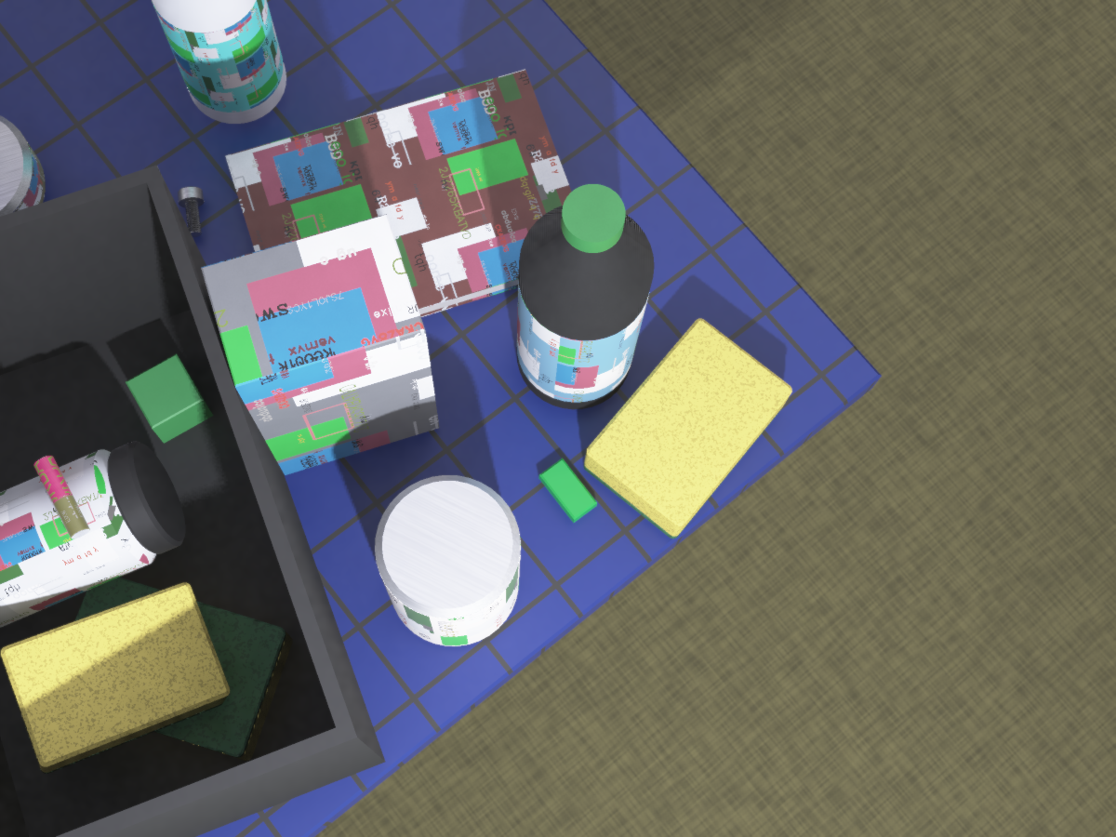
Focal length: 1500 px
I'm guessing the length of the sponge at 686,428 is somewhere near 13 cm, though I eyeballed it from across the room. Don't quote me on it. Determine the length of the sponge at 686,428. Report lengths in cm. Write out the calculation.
Distance from the camera: about 86.7 cm
Edge pixels: (625, 501), (746, 352)
Span in the image = sqrt((746 - 625)^2 + (501 - 352)^2) = 192 px
Actual span = distance from the camera * span in the image / focal length = 86.7 * 192 / 1500 = 11.1 cm
